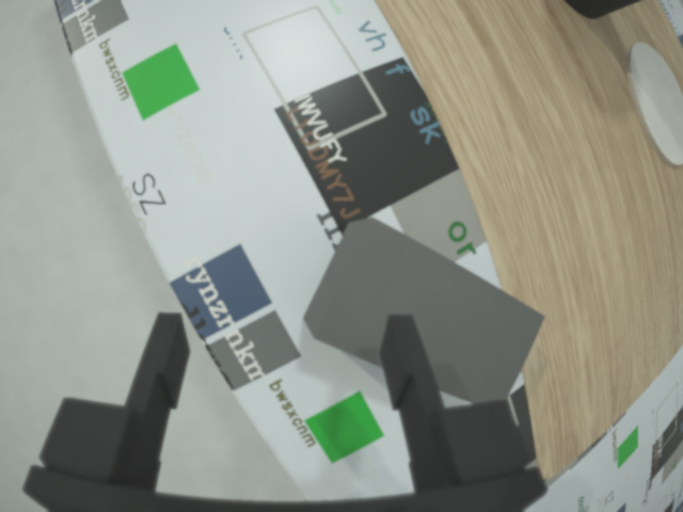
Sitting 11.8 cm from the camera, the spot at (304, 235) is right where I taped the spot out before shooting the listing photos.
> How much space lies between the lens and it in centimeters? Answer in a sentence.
The distance from the camera to the spot at (304, 235) is 11.8 cm.
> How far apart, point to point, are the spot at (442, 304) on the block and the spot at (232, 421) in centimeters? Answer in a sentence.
The straight-line distance between the spot at (442, 304) on the block and the spot at (232, 421) is 75.3 cm.
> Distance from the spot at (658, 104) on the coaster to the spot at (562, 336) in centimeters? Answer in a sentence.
The straight-line distance between the spot at (658, 104) on the coaster and the spot at (562, 336) is 16.4 cm.
